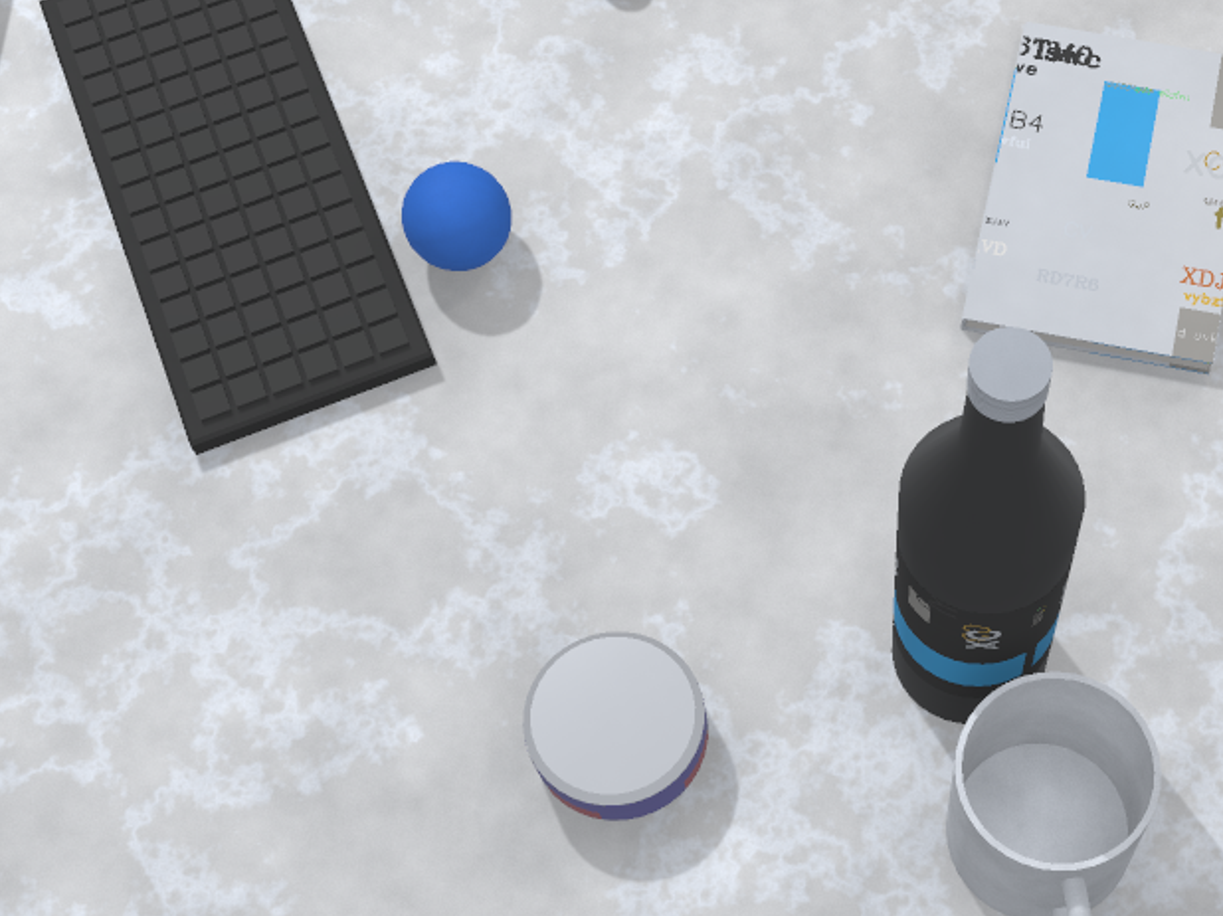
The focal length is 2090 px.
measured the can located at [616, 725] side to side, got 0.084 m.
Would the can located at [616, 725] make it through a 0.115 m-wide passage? Yes.
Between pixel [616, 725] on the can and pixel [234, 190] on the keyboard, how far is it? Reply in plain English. It comes to 0.377 m.
